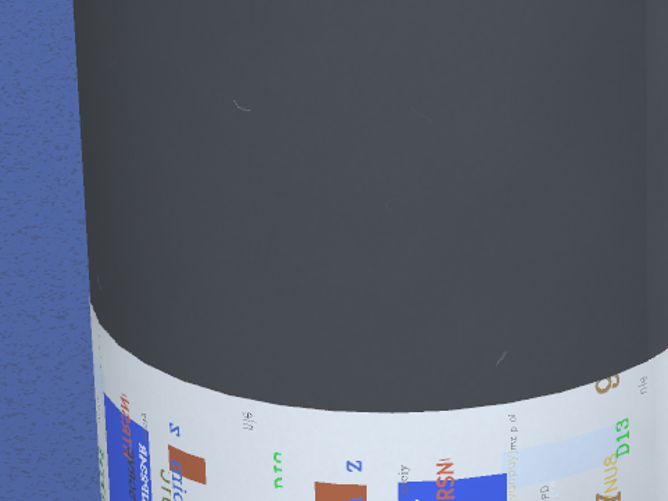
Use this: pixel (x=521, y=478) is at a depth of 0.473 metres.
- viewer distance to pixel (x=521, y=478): 0.473 metres
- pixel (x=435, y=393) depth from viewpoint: 0.468 metres
